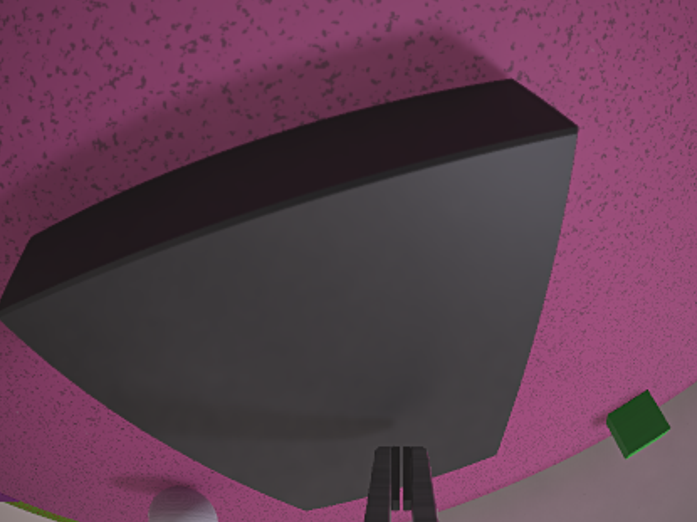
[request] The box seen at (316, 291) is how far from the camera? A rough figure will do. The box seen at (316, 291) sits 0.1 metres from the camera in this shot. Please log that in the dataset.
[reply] 0.1 metres.
